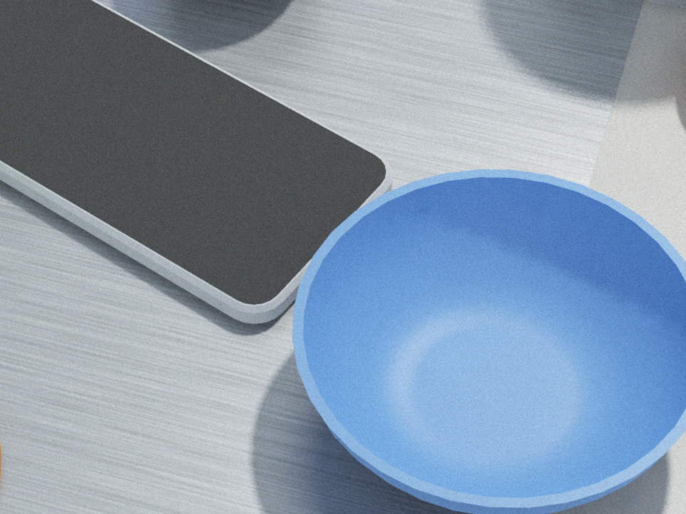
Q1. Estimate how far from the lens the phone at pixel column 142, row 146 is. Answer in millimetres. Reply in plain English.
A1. Along the camera's viewing axis, the phone at pixel column 142, row 146 is 687 millimetres out.

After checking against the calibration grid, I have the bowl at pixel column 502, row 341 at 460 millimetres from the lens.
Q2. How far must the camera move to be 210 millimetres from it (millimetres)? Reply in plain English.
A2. That comes to 250 millimetres.

